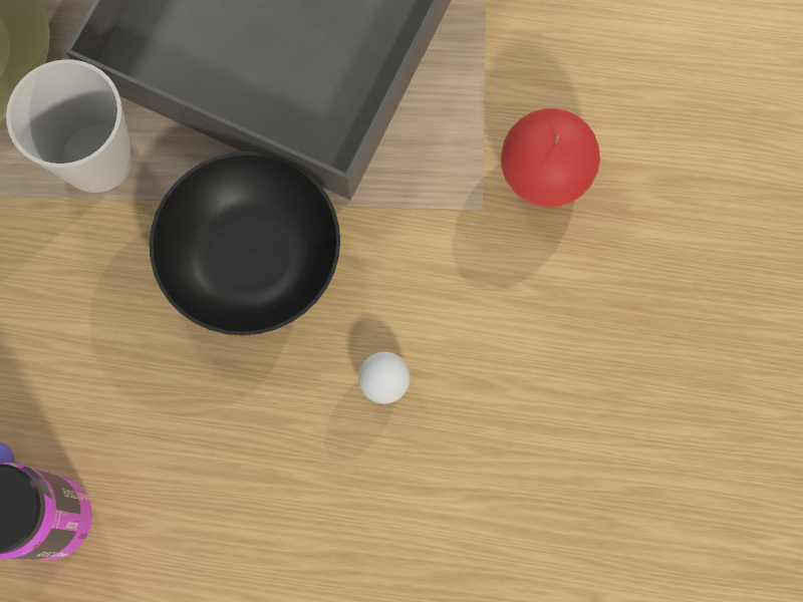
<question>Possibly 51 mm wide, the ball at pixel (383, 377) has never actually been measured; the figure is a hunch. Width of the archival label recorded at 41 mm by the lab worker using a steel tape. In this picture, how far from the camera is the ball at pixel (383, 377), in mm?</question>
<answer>887 mm.</answer>
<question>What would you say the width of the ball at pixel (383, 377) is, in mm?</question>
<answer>38 mm.</answer>
